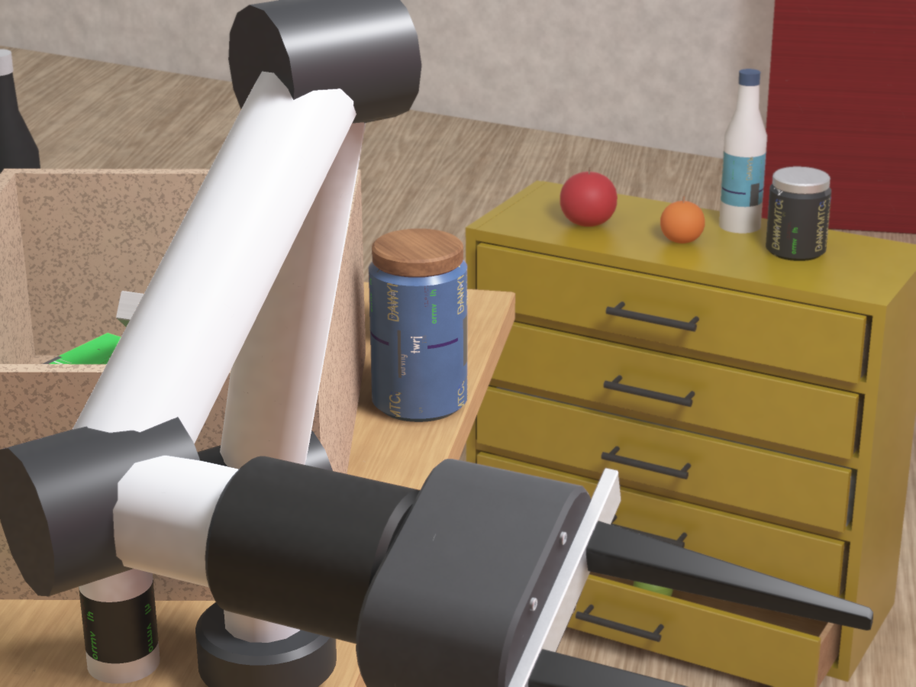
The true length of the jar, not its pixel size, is 16 centimeters.
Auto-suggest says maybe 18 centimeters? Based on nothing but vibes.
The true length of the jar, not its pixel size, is 16 centimeters.
